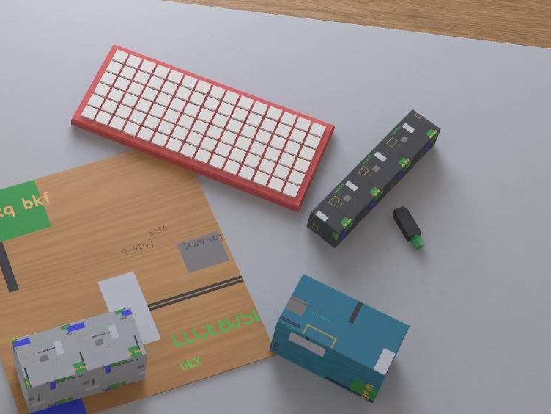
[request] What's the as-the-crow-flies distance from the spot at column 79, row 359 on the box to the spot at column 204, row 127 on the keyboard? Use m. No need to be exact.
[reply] 0.4
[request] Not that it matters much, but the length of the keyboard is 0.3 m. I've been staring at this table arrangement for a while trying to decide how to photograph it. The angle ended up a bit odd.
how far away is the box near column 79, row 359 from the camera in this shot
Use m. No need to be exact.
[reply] 1.5
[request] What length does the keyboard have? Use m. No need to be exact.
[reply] 0.3
